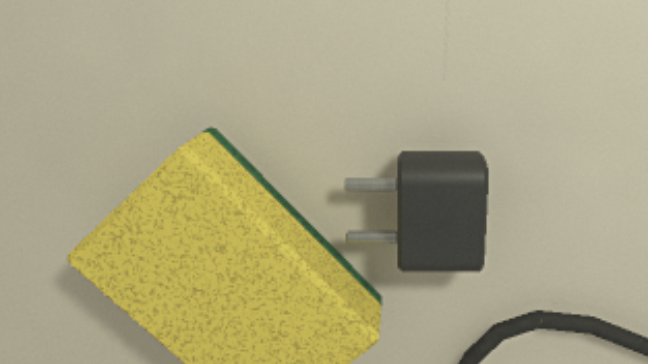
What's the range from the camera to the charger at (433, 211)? The charger at (433, 211) has a depth from the camera of 18.6 centimeters.
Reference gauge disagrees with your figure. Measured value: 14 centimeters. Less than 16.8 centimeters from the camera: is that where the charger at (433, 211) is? Yep.
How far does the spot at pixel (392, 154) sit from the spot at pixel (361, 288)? Between the spot at pixel (361, 288) and the spot at pixel (392, 154), the distance is 3.7 centimeters.
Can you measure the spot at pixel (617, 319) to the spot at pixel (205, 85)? From the spot at pixel (617, 319) to the spot at pixel (205, 85) it is 13 centimeters.
